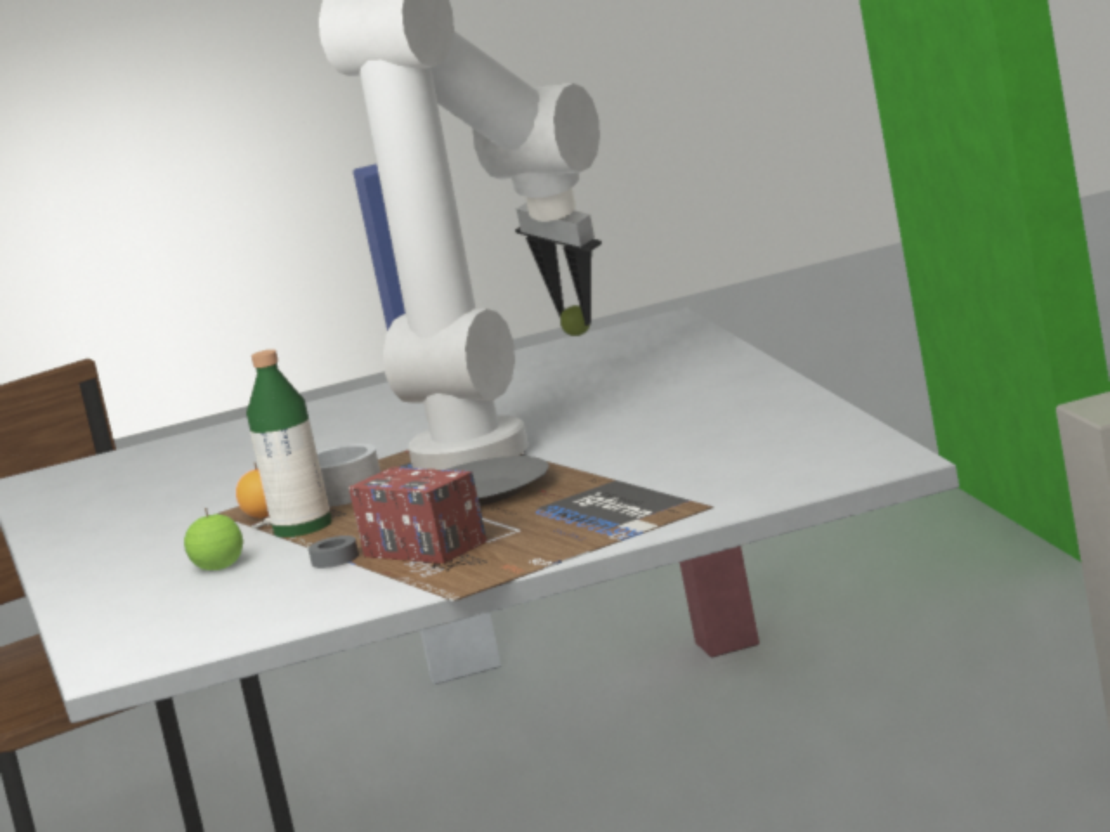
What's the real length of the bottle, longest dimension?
22 cm

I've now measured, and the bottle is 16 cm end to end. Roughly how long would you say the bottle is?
16 cm

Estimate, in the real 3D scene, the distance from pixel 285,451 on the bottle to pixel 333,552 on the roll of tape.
13 cm

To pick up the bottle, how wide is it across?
5 cm

